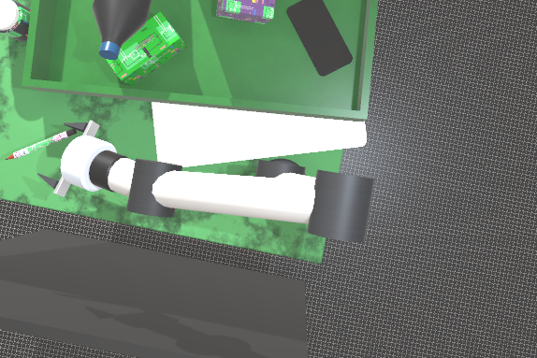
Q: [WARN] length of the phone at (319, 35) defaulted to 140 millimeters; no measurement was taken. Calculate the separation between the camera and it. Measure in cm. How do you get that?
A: Real size ~ 14.2 cm
Endpoints: (301, 1), (337, 69)
Apparent size = sqrt((337 - 301)**2 + (69 - 1)**2) = 77 px
Focal length ~ 620 px
Depth = focal length * real size / apparent size = 620 * 14.2 / 77 = 114.3 cm
